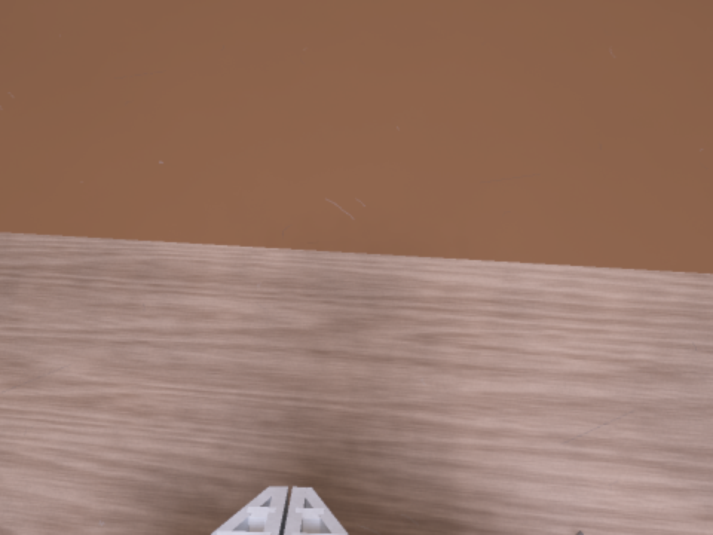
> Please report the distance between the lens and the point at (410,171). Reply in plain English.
The point at (410,171) has a depth from the camera of 0.258 m.
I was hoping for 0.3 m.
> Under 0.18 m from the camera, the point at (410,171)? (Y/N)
N
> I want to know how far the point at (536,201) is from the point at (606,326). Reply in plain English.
The segment joining the point at (536,201) and the point at (606,326) has a length of 0.055 m.
